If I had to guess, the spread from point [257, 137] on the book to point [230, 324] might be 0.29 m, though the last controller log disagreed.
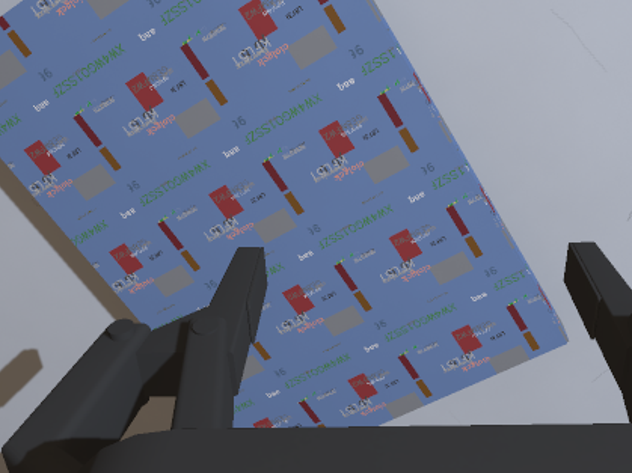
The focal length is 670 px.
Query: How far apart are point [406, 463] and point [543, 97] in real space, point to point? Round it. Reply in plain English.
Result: approx 0.21 m
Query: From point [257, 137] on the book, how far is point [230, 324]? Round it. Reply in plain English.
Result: Around 0.14 m, point to point.
